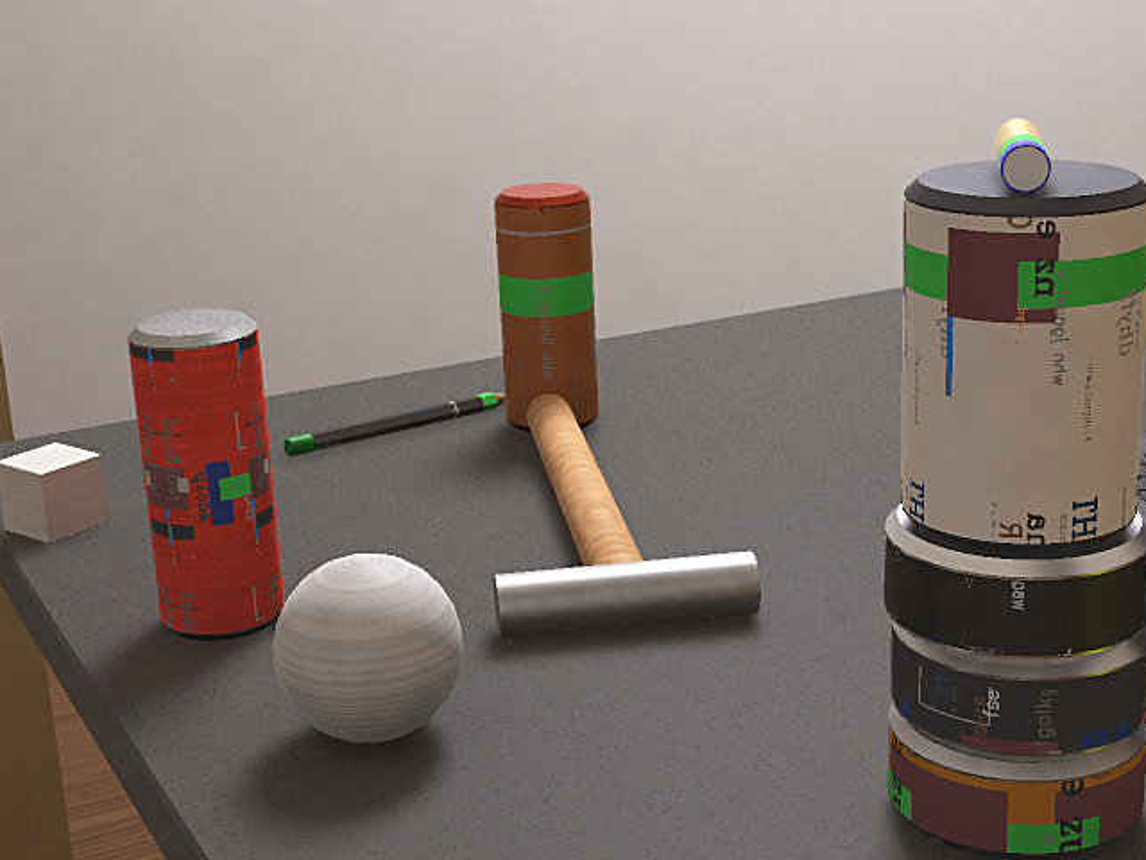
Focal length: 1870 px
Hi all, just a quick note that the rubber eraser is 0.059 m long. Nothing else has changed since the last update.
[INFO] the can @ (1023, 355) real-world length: 0.109 m.
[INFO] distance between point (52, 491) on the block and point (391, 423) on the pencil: 0.213 m.
